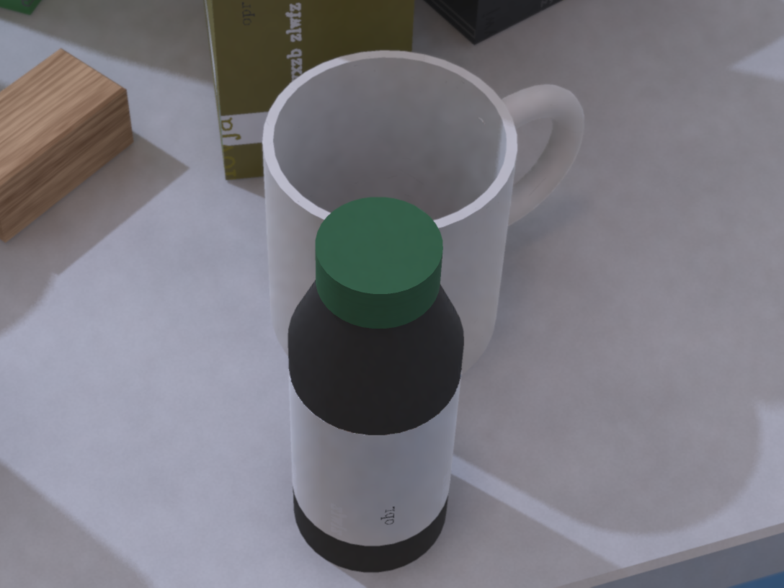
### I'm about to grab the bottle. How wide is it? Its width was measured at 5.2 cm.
Using the given value, 5.2 cm.

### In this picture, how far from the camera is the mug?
Depth: 62 cm.

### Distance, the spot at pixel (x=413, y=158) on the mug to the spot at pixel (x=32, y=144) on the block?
14.9 cm

